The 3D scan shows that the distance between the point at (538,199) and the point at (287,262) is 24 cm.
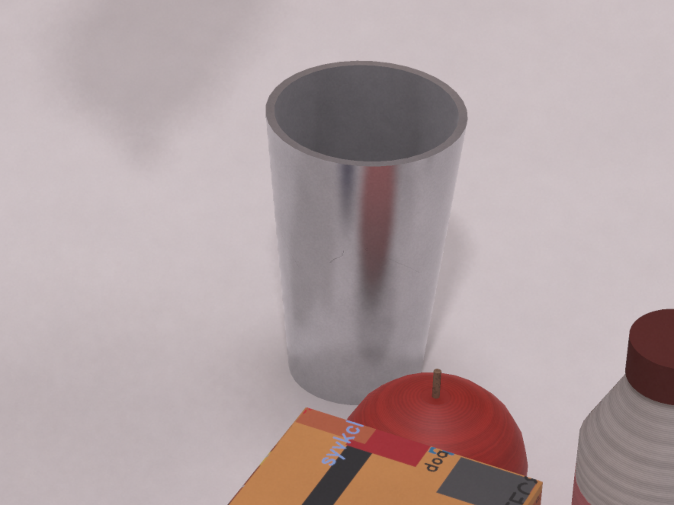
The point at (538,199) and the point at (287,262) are 24 cm apart.
